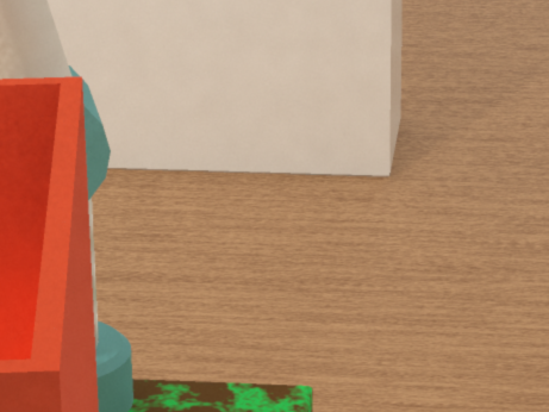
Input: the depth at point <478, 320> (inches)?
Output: It's 121.9 inches away.
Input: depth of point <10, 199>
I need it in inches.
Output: The camera is 32 inches from point <10, 199>.
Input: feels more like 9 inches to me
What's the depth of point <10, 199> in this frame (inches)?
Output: Somewhere near 32 inches.
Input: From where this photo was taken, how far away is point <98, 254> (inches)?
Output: It's roughly 132.1 inches from the lens.
